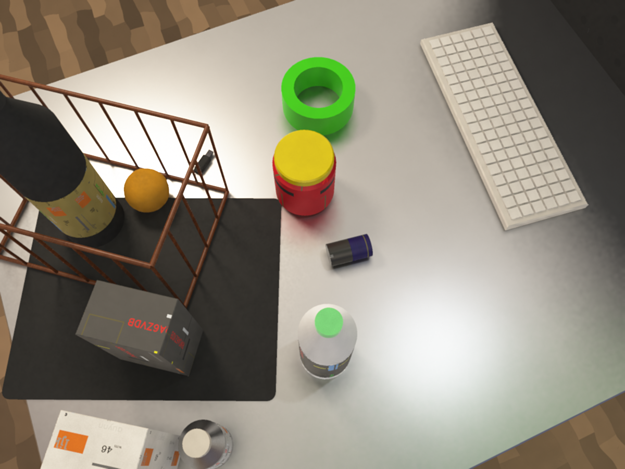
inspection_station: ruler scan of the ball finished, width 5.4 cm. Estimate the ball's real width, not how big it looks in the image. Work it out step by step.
Physical span = 5.4 cm, as given
There's nothing to calculate: the width is 5.4 cm.
